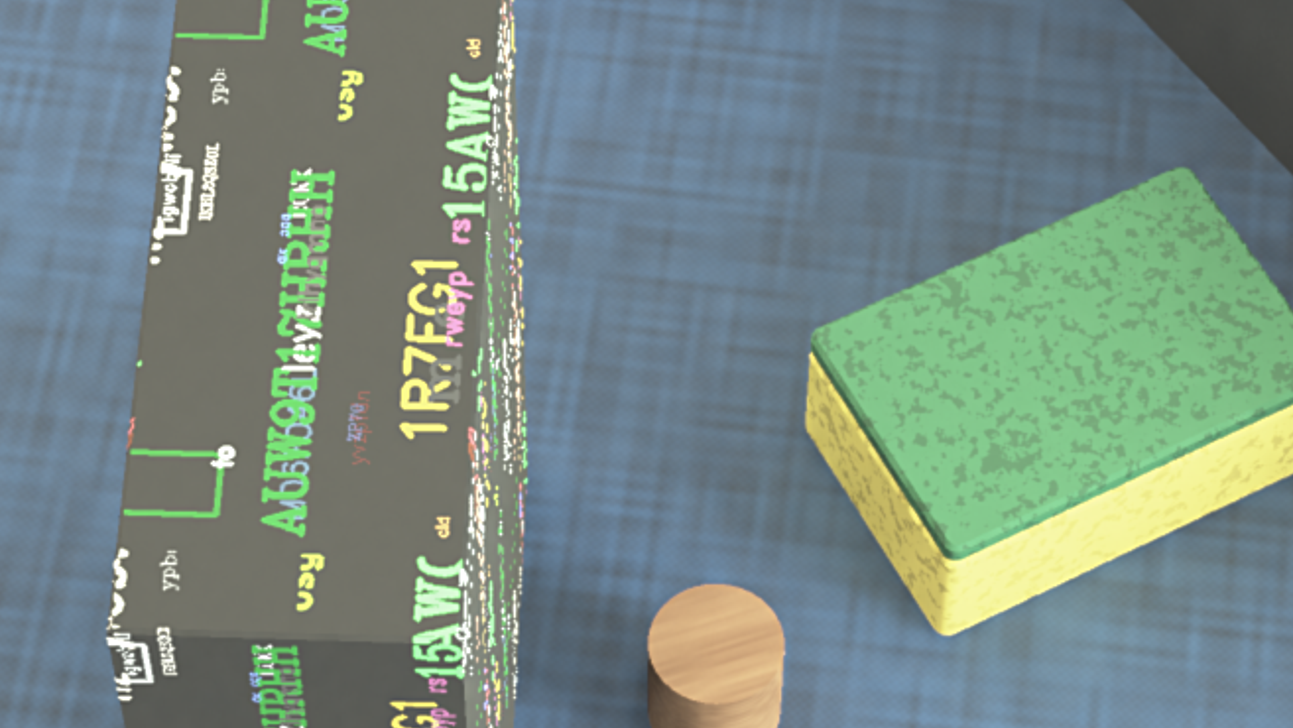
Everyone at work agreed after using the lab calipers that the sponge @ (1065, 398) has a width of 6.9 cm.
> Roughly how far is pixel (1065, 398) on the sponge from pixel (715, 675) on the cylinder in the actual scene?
About 9.5 cm.
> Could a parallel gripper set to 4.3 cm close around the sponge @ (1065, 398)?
No.
